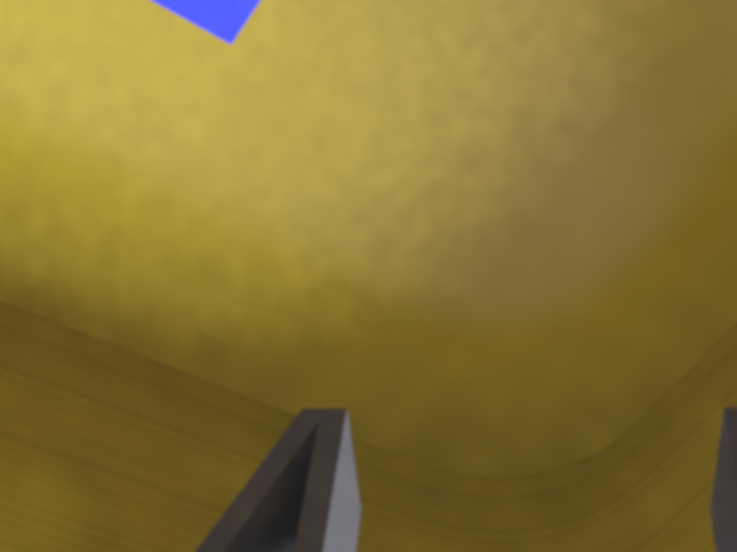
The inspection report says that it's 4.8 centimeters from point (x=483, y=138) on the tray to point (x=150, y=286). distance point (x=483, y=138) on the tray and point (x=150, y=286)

No need to estimate: it's 4.8 centimeters.

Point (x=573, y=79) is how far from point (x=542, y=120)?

0.7 centimeters

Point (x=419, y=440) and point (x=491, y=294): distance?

It comes to 2.9 centimeters.

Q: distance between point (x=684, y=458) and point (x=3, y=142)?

I get 9.3 centimeters.

